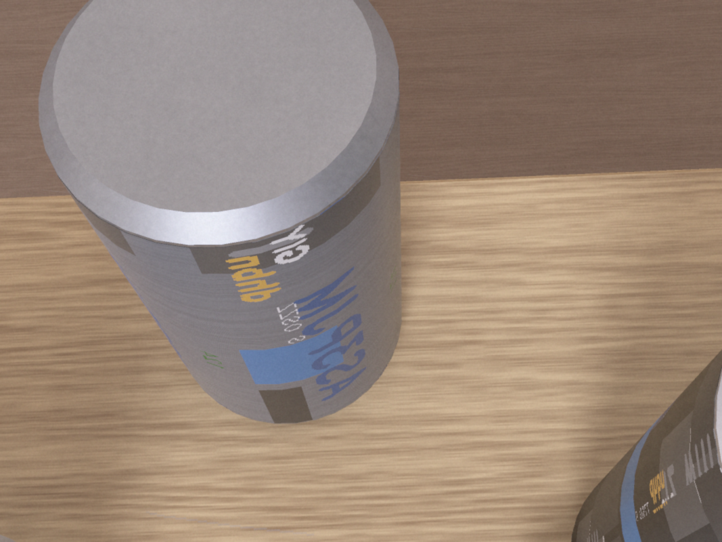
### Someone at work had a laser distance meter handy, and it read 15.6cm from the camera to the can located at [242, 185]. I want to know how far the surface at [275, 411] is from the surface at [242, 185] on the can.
Approx. 10.6cm

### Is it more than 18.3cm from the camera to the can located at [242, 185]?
No

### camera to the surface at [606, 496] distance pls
Approx. 20.3cm

